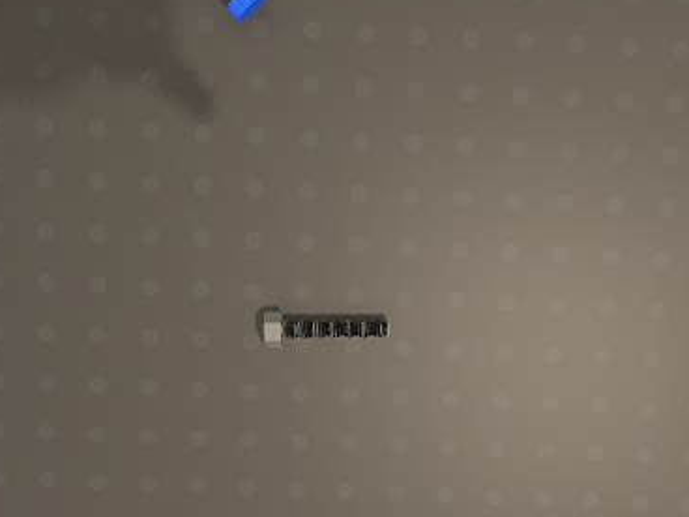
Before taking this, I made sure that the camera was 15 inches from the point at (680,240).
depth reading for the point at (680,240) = 15 inches
